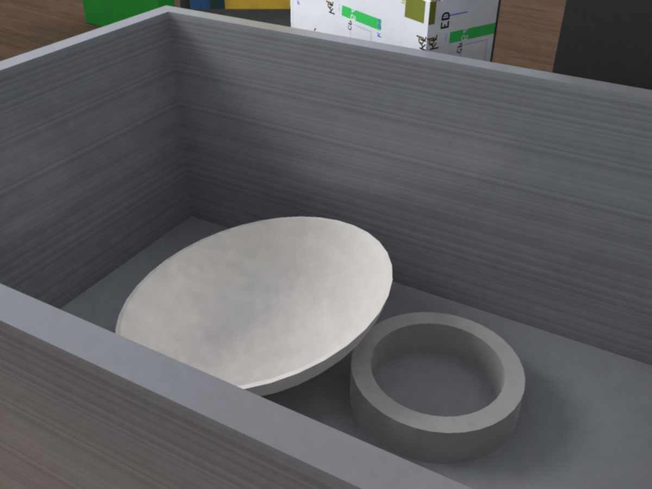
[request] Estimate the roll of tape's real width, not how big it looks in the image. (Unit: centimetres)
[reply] 9.4 centimeters
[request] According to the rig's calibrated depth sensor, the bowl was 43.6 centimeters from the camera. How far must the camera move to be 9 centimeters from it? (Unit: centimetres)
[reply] 34.6 centimeters
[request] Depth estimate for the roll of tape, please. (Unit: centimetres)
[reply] 33.3 centimeters
